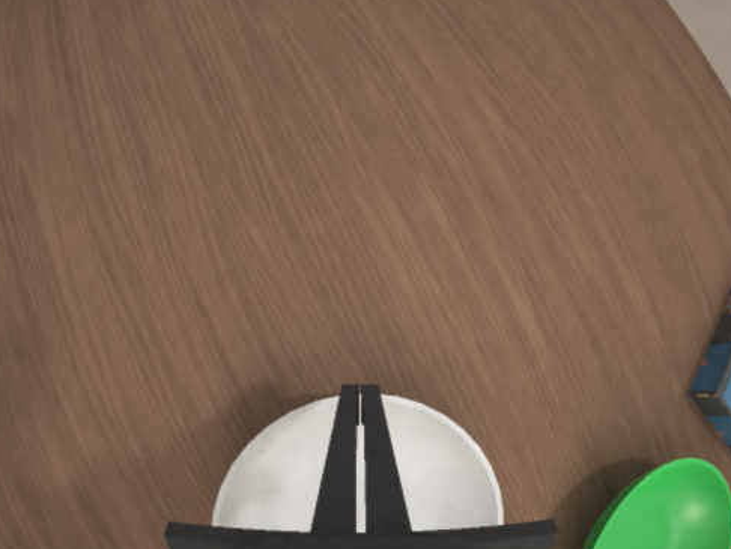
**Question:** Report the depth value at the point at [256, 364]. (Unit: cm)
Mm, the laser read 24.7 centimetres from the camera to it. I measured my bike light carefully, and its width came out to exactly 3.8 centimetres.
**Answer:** 24.7 centimetres

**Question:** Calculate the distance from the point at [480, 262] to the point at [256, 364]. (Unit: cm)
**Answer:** 14.6 centimetres

